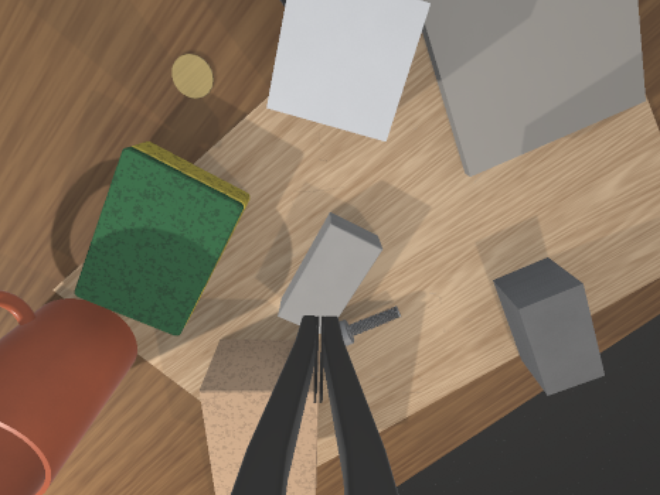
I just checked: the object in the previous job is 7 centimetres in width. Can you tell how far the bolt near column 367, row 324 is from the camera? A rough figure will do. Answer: 27 centimetres.
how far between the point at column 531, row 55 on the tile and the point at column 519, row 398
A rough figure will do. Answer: 28 centimetres.
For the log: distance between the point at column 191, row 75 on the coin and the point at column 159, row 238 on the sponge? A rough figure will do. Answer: 10 centimetres.
